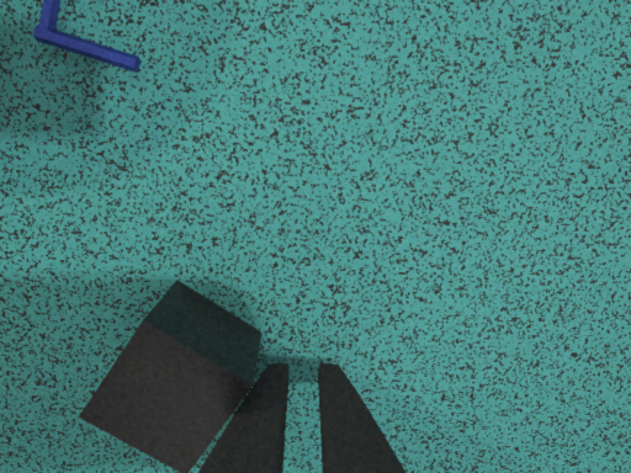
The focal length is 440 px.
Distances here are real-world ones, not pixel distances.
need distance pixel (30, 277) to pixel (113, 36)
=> Just about 7.8 centimeters.
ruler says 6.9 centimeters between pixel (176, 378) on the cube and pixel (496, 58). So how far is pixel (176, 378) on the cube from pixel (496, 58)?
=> Straight line: 6.9 centimeters.
